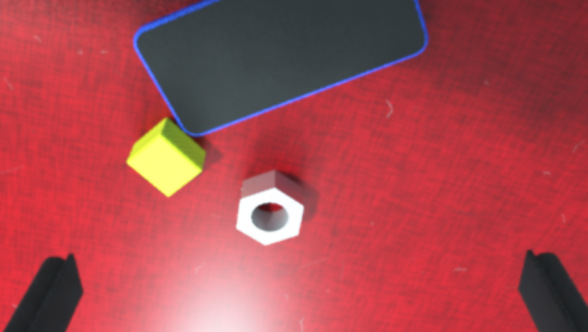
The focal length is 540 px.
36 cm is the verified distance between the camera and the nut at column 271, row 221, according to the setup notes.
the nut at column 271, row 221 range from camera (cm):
36
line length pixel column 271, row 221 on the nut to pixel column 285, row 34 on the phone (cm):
13
